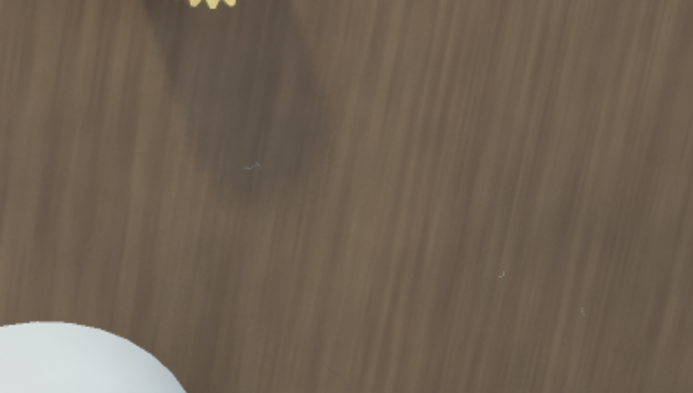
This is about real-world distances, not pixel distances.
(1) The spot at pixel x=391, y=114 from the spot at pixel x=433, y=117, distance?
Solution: 1 cm
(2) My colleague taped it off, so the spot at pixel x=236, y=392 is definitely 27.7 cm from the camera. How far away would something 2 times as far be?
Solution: 55.4 cm
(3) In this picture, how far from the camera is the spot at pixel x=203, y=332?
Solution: 27 cm
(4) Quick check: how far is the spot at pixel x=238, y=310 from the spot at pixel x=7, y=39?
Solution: 8.2 cm
